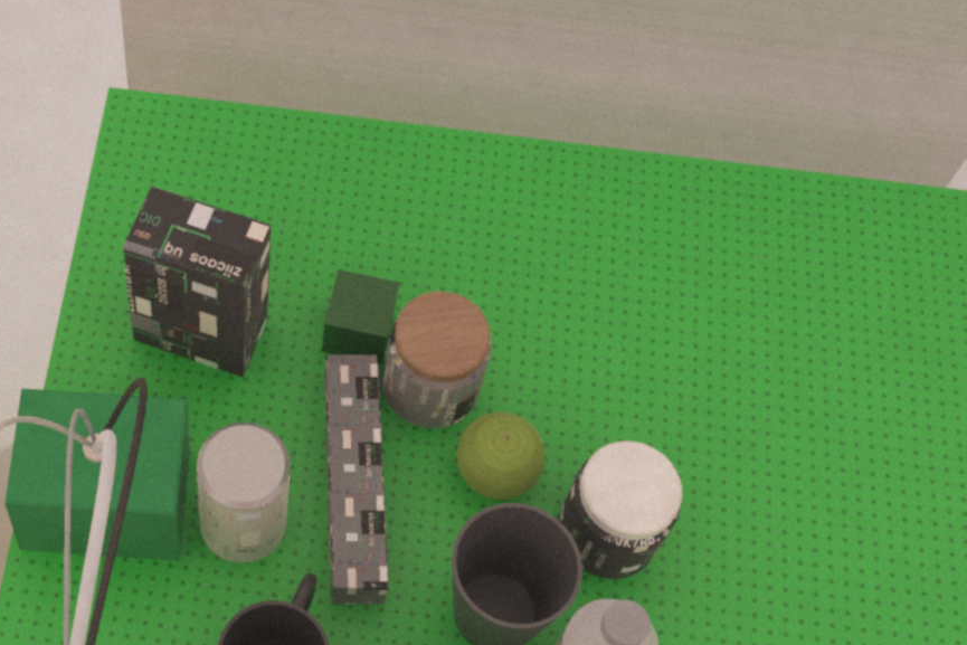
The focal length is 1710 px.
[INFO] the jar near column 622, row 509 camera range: 48 inches
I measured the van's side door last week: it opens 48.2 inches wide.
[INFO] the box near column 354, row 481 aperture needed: 1.6 inches
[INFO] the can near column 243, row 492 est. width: 2.5 inches
